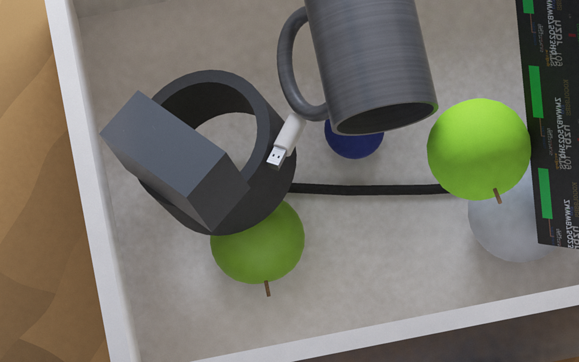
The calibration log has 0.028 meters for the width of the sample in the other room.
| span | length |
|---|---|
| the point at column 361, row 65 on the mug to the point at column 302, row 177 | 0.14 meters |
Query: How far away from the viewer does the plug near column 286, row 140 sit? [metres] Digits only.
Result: 1.19
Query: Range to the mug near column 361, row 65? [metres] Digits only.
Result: 1.15
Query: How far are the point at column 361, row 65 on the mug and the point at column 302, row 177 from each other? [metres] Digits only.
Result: 0.14
